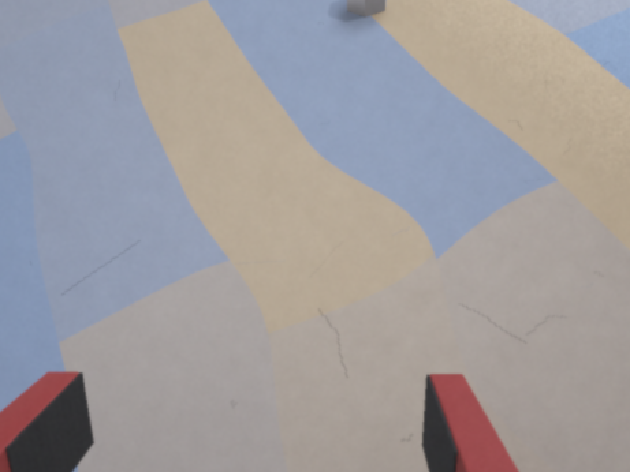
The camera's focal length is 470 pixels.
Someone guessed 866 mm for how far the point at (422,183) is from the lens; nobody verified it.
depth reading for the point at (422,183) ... 176 mm
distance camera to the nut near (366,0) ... 232 mm
